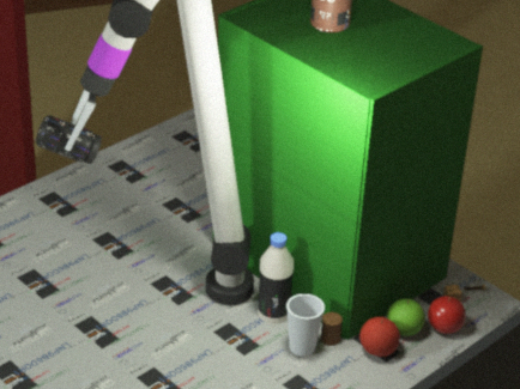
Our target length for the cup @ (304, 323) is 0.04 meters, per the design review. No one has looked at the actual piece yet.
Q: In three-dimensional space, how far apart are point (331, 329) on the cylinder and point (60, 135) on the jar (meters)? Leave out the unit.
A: 0.65
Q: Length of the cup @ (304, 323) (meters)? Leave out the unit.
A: 0.12
